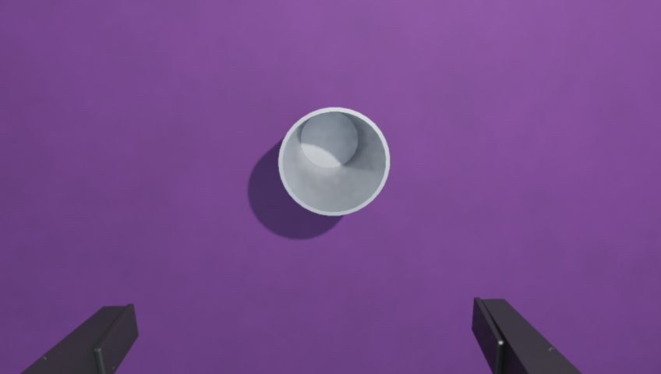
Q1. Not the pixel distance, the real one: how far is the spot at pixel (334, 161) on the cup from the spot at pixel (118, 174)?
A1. ~21.3 cm

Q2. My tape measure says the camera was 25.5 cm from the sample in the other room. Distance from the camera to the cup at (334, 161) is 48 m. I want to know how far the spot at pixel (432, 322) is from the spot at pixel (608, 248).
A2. ~20.7 cm

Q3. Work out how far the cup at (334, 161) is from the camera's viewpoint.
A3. That 48 m doesn't fit this picture. I'd estimate 48.5 cm.

